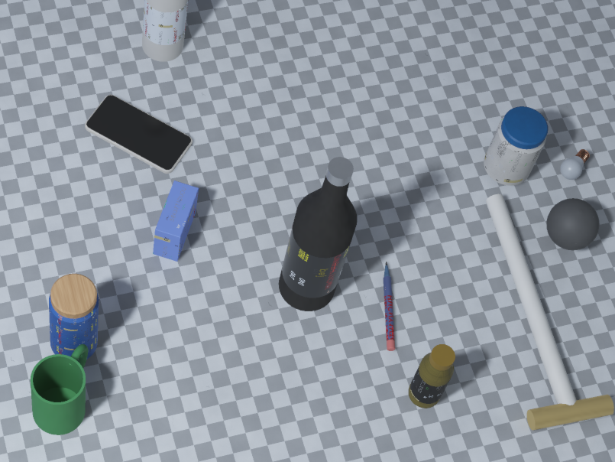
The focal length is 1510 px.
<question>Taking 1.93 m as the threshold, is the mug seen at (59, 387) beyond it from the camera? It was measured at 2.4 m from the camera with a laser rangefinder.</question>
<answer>Yep.</answer>
